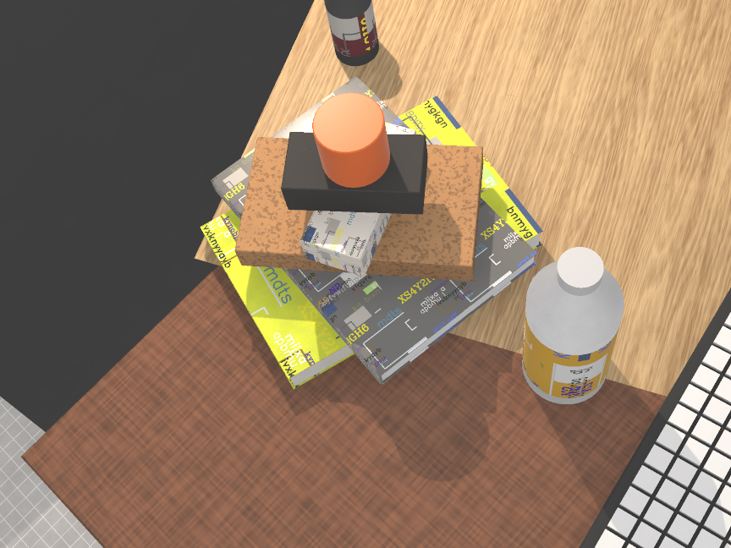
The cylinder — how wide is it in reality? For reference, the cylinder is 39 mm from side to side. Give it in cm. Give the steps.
Real size = 3.9 cm (given)
So the width is 3.9 cm.
